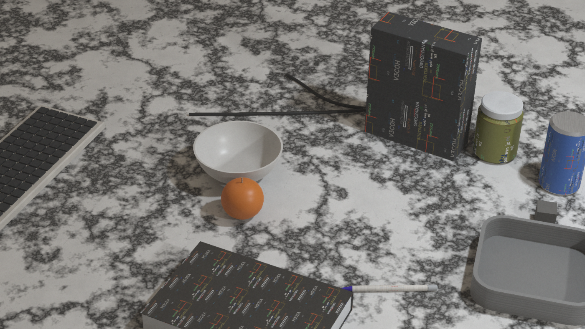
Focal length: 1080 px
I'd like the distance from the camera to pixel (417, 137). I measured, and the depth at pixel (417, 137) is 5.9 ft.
5.9 ft.
